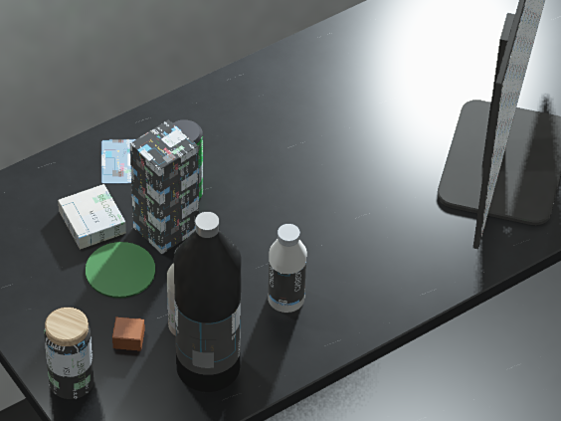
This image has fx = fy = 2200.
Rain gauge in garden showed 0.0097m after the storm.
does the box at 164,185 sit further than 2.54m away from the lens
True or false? true
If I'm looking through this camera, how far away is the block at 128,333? 3.03m
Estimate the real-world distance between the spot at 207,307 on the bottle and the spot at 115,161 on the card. 0.48m
